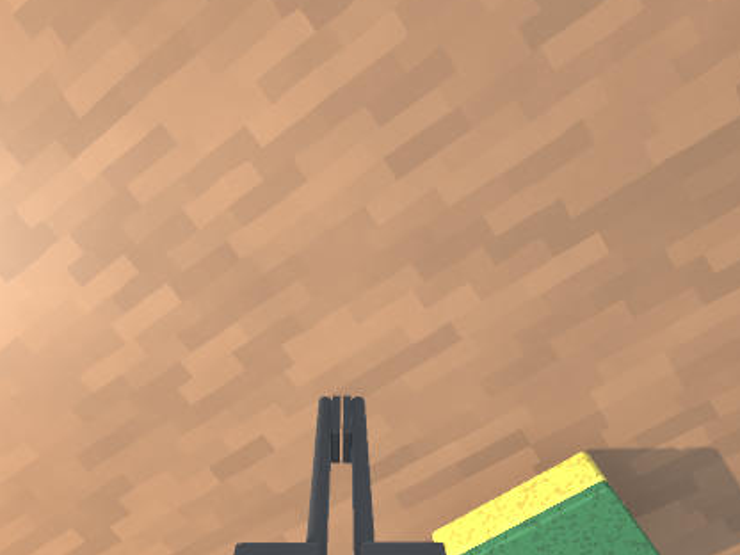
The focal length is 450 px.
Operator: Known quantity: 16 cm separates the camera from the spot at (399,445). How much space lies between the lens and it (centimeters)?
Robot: 16
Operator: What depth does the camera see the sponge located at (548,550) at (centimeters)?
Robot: 14.6
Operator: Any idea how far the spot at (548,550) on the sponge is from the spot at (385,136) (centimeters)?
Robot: 14.2
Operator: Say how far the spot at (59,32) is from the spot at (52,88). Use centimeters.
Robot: 1.6
